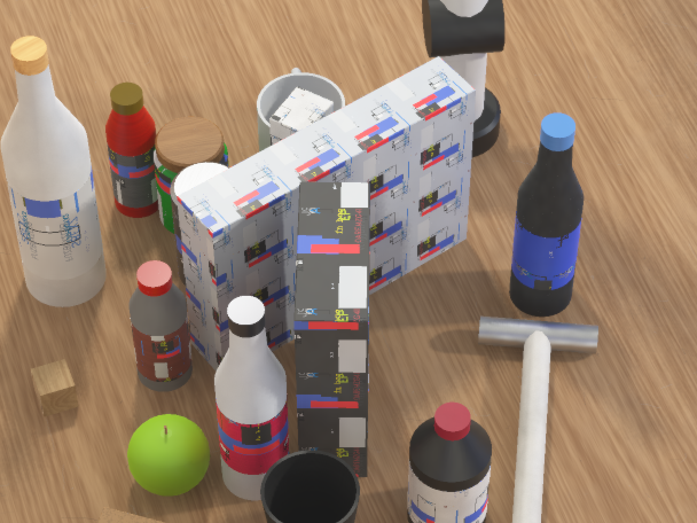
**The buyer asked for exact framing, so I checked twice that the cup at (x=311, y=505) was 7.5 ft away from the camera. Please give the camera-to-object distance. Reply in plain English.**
According to the information above, 7.5 ft.

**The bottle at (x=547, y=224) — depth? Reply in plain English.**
7.9 ft from the camera.

